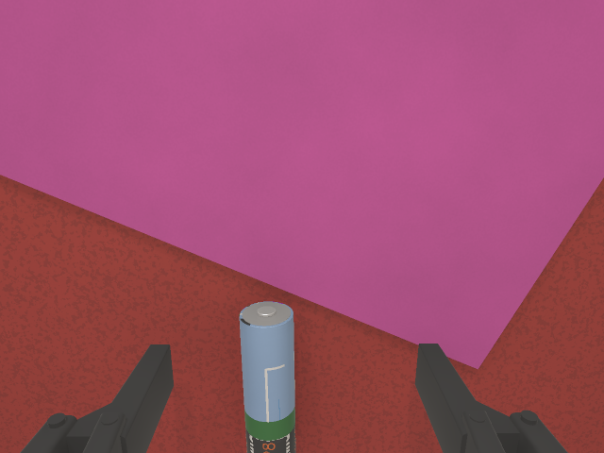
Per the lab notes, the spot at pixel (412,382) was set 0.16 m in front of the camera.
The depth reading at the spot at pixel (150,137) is 0.13 m.
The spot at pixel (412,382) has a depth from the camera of 0.16 m.
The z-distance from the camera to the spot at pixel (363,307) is 0.15 m.
